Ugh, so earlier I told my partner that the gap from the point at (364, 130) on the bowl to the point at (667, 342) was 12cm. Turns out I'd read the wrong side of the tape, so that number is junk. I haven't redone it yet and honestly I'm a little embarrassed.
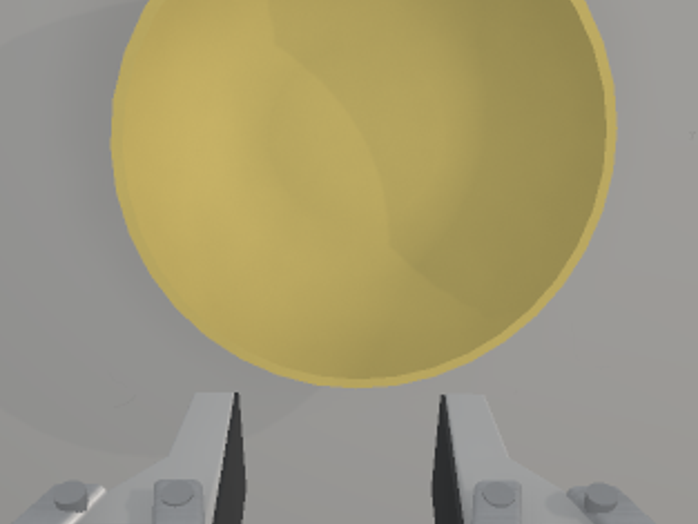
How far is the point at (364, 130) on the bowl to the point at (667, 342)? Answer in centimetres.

13.6cm

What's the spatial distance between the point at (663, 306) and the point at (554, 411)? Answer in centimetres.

5.4cm

